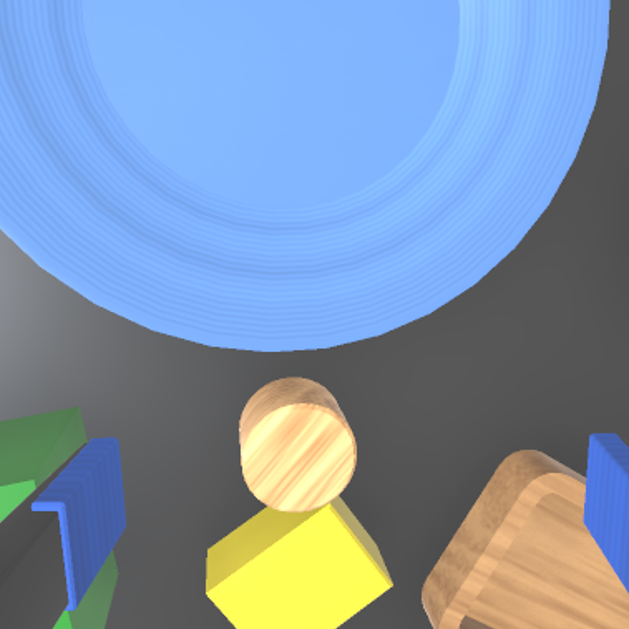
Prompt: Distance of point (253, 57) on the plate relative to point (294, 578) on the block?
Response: Roughly 16.2 cm in a straight line.

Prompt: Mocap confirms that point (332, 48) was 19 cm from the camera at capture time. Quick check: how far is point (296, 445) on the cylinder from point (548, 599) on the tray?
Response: It comes to 13.4 cm.

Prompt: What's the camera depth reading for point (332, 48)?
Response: 19 cm, as you mentioned.

